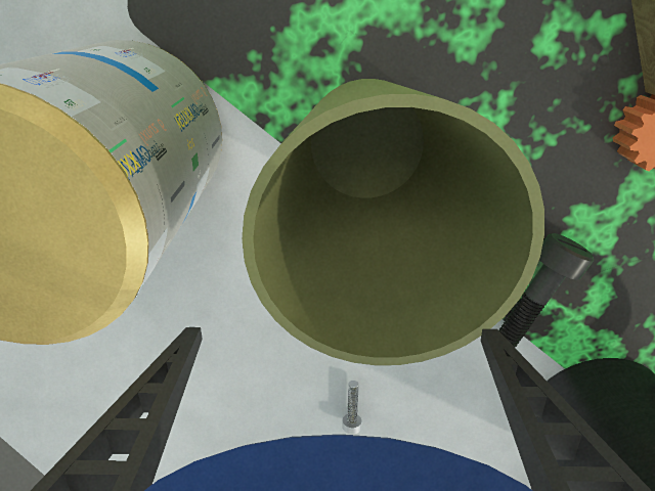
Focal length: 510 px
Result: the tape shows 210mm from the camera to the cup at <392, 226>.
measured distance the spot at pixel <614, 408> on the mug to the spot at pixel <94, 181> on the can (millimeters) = 255
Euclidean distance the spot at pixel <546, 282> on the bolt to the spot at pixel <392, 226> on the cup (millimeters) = 87
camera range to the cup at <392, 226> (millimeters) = 210
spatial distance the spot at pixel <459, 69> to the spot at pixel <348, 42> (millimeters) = 48
